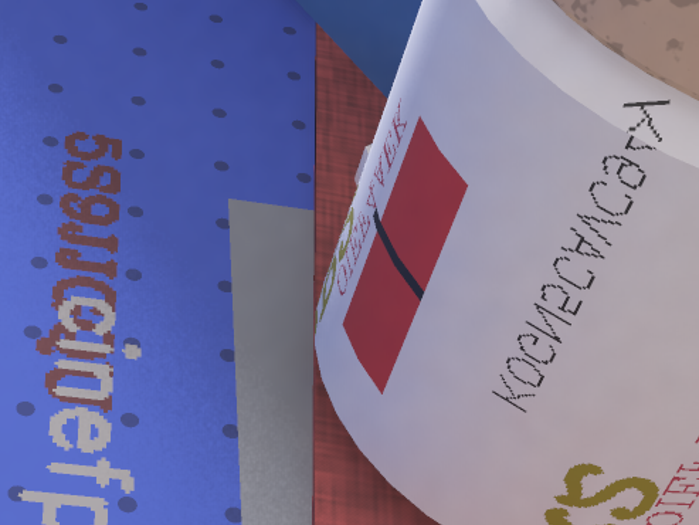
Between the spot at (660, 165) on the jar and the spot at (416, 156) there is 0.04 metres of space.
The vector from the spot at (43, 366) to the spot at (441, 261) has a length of 0.07 metres.
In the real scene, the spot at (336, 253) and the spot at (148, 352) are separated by 0.03 metres, point to point.
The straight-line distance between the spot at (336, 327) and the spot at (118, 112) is 0.08 metres.
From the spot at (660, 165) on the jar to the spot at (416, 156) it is 0.04 metres.
